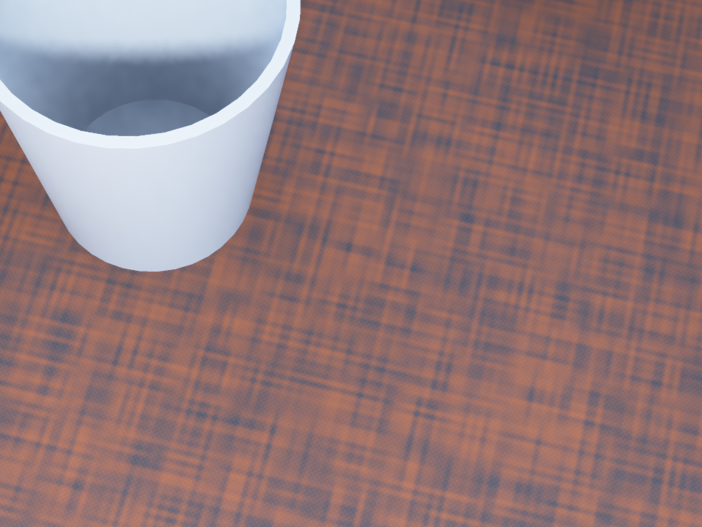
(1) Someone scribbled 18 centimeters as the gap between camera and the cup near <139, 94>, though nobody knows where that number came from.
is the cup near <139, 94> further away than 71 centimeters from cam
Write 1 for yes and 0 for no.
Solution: 0
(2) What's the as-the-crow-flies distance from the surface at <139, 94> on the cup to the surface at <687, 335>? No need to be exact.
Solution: 15 centimeters
